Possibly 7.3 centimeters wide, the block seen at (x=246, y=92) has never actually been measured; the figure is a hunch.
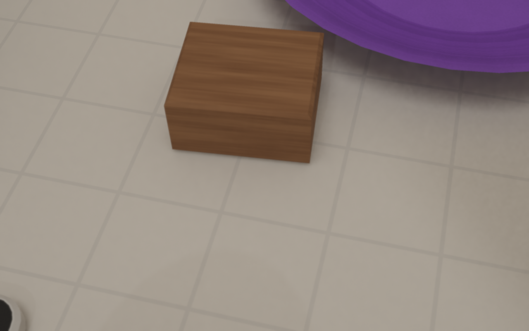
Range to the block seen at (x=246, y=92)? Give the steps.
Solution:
True size ≈ 5.0 cm
Edge pixels: (170, 83), (318, 98)
Size in pixels = √((318 − 170)² + (98 − 83)²) = 149 px
Focal length ≈ 740 px
Distance = focal length × true size / size in pixels = 740 × 5.0 / 149 = 24.8 cm
